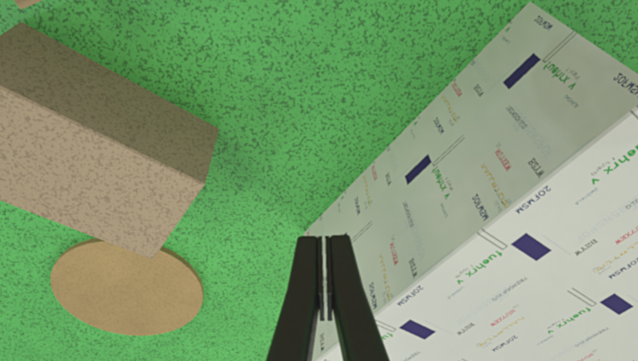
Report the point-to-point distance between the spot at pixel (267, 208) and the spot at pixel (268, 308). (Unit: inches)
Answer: ~3.7 in
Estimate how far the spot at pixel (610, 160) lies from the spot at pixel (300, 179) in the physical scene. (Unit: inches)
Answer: ~6.1 in
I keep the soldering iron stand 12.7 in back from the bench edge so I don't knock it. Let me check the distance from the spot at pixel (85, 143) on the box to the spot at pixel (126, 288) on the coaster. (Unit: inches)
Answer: ~5.9 in
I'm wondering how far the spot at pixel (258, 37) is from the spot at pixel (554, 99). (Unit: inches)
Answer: ~5 in
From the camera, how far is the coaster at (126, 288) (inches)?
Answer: ~11.8 in
